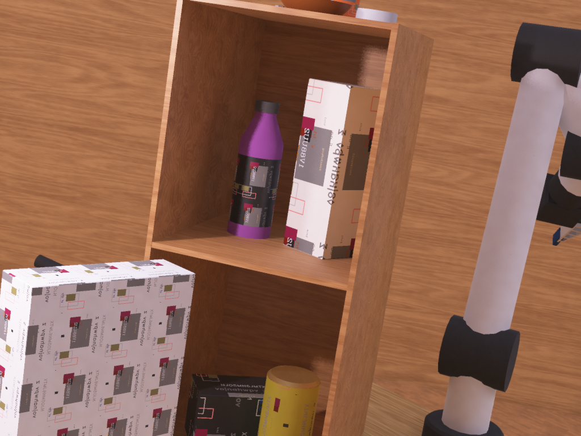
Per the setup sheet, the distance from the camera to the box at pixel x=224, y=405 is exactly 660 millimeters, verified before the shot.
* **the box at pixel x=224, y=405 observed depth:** 660 millimeters
